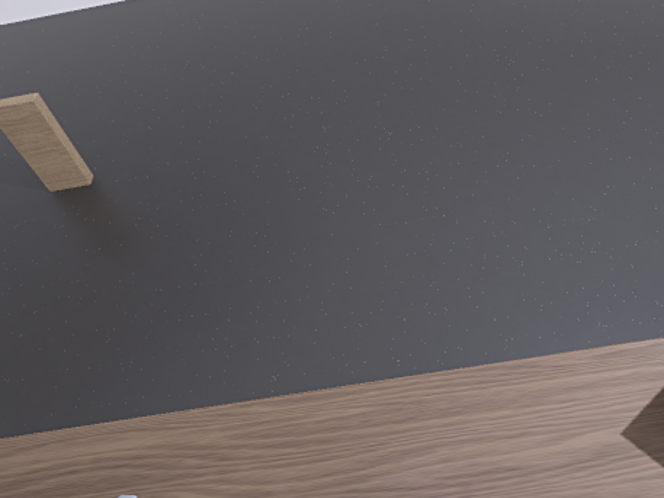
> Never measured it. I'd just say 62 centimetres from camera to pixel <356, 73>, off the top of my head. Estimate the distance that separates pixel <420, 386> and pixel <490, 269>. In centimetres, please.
131
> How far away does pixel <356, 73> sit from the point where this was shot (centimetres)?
270.3
